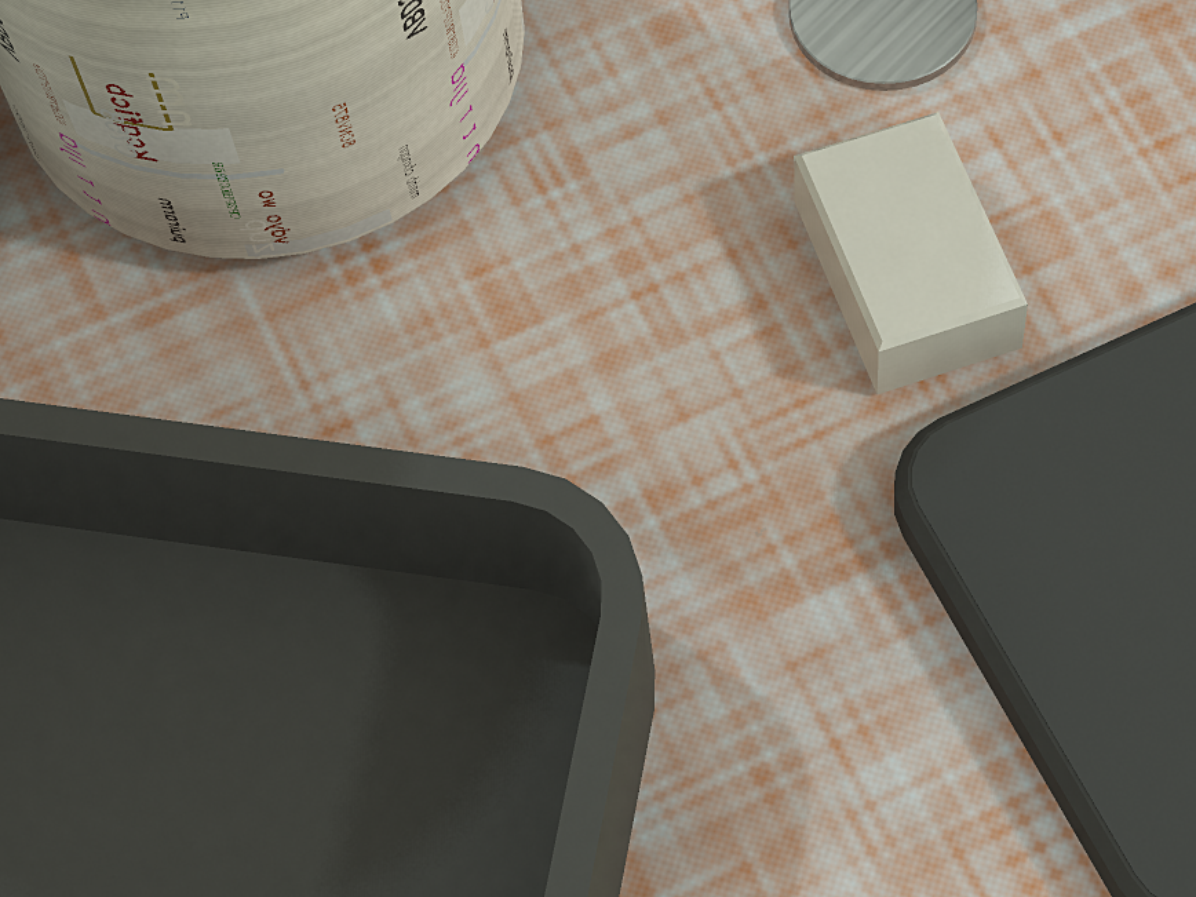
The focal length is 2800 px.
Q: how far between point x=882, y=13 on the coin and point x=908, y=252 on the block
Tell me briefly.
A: 45 millimetres
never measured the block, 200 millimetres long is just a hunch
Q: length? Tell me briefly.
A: 32 millimetres.
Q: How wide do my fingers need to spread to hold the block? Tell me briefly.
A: I'd say 21 millimetres.
